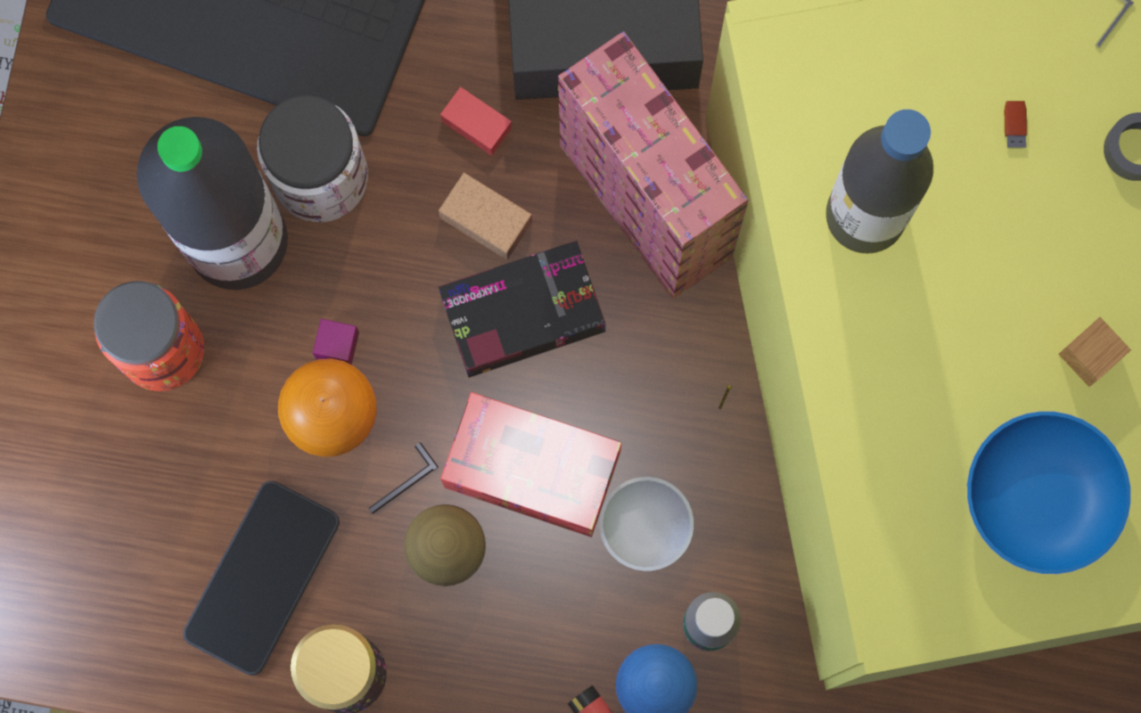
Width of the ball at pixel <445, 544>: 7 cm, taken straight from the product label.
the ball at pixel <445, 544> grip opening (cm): 7
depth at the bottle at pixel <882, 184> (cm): 177
